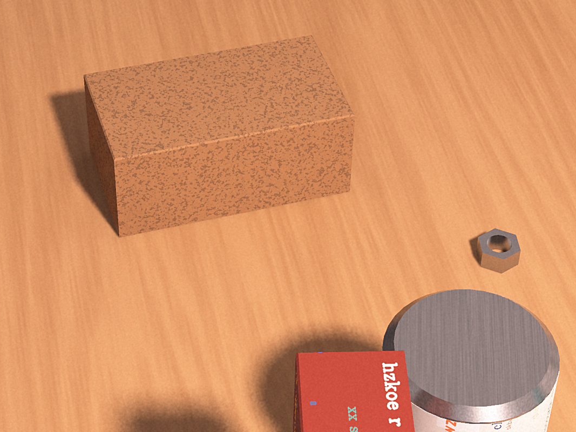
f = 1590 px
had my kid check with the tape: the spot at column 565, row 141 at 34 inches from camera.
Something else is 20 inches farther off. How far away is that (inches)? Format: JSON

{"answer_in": 54}

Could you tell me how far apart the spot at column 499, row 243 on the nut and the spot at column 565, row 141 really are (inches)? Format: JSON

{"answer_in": 3.8}

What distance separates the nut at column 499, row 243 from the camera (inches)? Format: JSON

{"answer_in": 31.4}

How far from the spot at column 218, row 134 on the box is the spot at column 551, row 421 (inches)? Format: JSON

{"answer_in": 8.4}

